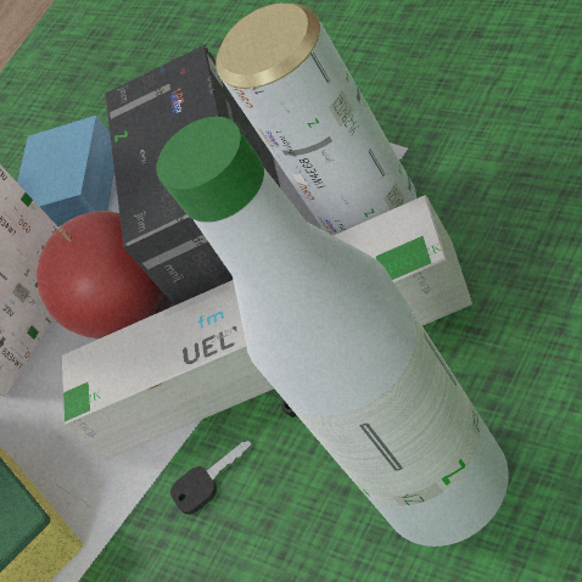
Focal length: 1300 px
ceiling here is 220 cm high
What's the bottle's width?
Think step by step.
Depth: about 47.2 cm
Endpoints: (263, 374), (395, 286)
Span in the image = sqrt((395 - 263)^2 + (374 - 286)^2) = 159 px
True span = depth * span in the image / focal length = 47.2 * 159 / 1300 = 5.8 cm
